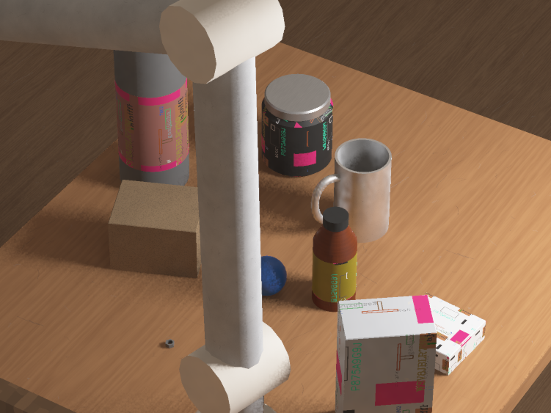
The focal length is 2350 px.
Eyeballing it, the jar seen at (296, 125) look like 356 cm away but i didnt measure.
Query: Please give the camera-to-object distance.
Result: 290 cm
